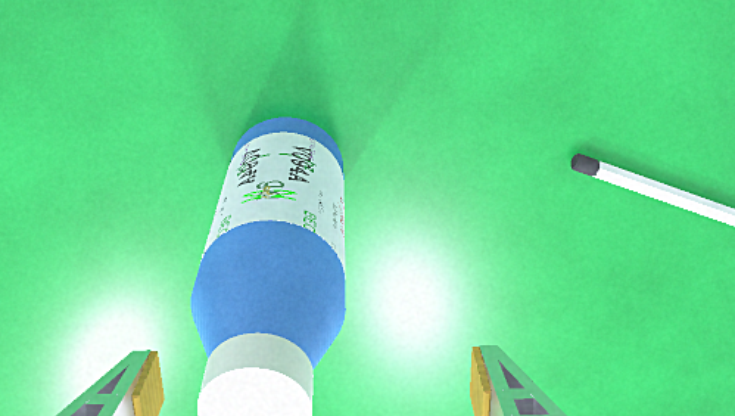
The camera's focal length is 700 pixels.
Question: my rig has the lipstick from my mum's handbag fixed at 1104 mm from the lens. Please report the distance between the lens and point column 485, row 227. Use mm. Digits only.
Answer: 322

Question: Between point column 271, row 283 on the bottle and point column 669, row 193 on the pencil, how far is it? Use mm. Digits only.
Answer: 193

